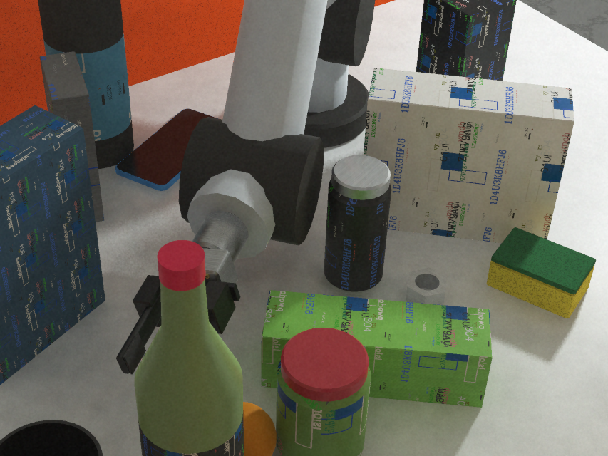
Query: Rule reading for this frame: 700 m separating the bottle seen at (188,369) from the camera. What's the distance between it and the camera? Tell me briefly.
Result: That 700 m doesn't fit this picture. I'd estimate 699 mm.
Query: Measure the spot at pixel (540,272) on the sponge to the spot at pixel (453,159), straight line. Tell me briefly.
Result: About 145 mm.
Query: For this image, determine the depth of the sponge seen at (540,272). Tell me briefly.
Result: Roughly 1053 mm from the viewpoint.
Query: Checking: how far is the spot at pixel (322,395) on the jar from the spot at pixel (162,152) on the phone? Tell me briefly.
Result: It comes to 500 mm.
